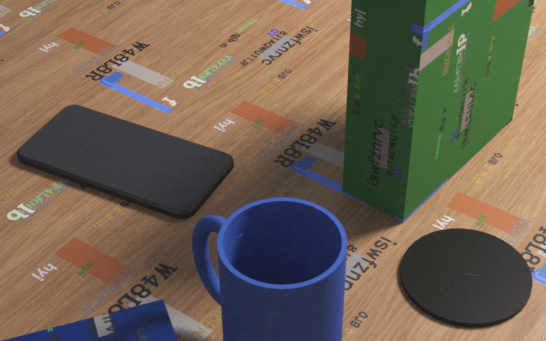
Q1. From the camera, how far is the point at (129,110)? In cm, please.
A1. 81.7 cm

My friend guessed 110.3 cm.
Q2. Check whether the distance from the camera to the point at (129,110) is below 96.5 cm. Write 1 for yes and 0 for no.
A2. 1

